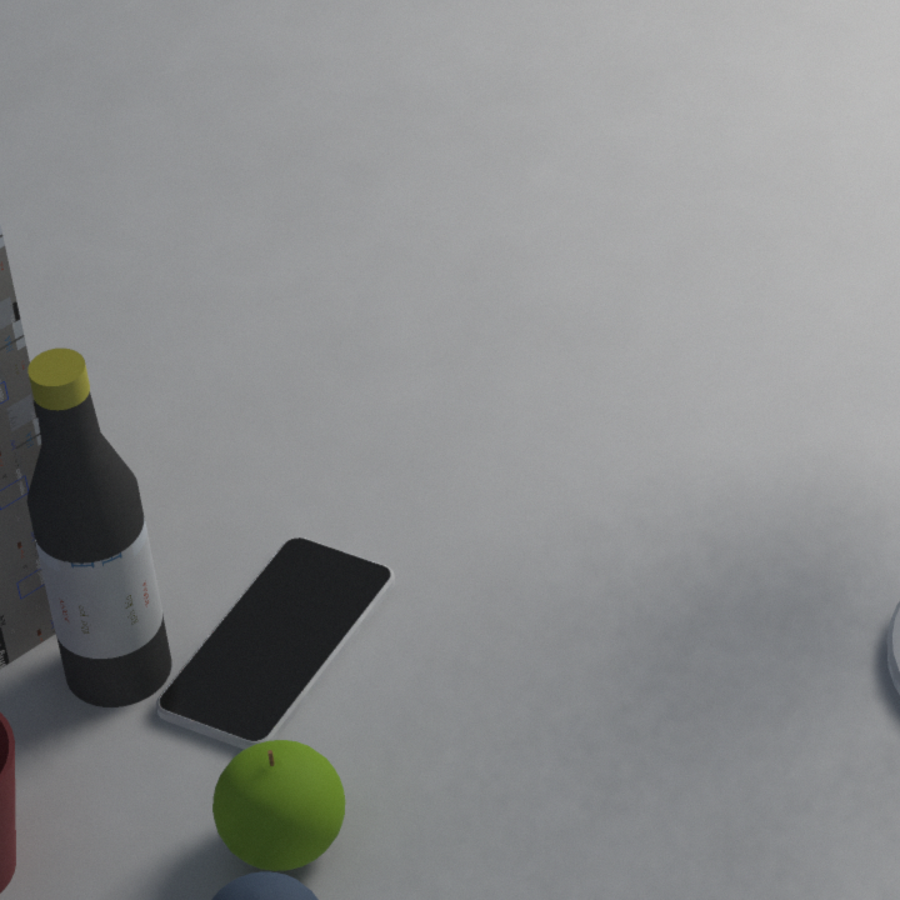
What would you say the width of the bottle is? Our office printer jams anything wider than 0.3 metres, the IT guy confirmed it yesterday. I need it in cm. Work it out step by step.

Distance from the camera ≈ 205.1 cm
Endpoints: (35, 538), (144, 516)
Apparent size = √((144 − 35)² + (538 − 516)²) = 111 px
Focal length ≈ 3800 px
Real size = distance from the camera × apparent size ÷ focal length = 205.1 × 111 ÷ 3800 = 6.0 cm
